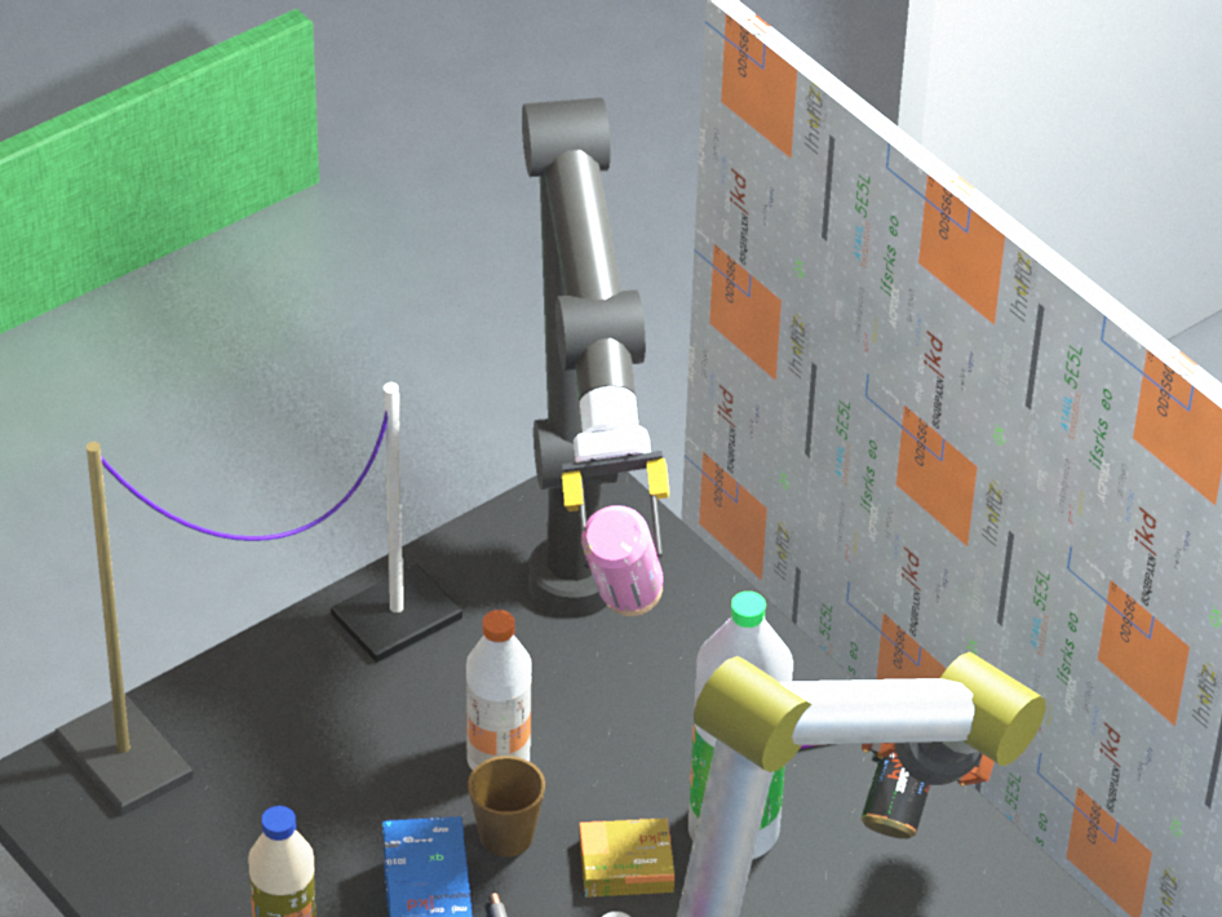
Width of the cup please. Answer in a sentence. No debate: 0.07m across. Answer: The answer is 0.07m.
